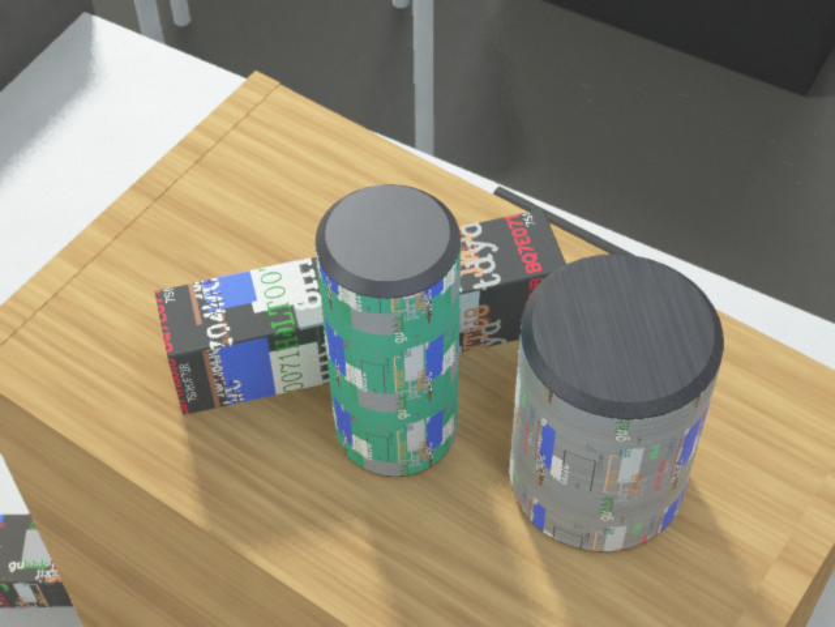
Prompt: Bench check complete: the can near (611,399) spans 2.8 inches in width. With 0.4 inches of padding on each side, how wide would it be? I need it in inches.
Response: 3.6

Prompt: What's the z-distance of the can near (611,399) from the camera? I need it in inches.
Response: 19.7

